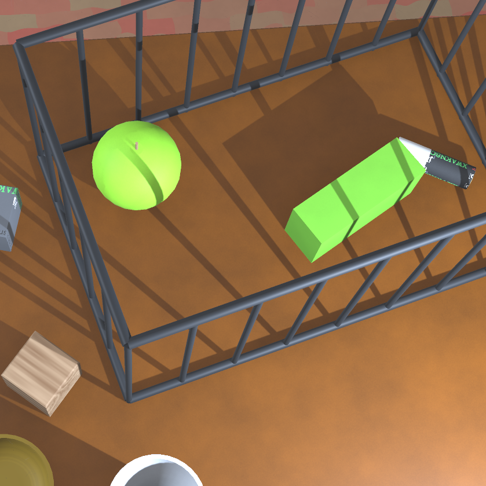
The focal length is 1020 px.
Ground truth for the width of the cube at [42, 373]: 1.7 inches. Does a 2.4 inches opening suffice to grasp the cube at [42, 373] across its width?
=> yes
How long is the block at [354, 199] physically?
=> about 4 inches
